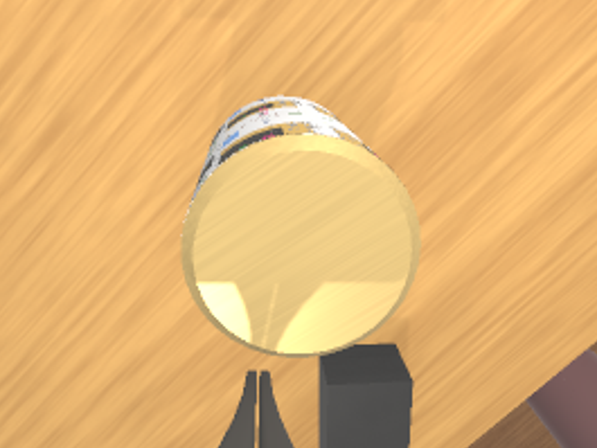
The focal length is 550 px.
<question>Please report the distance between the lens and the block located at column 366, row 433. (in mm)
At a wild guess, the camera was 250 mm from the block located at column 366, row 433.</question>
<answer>~282 mm</answer>
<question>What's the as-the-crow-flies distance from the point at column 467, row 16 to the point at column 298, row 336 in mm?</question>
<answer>~171 mm</answer>
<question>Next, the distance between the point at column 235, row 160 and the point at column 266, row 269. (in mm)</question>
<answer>~34 mm</answer>
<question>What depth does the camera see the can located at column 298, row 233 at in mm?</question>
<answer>~162 mm</answer>
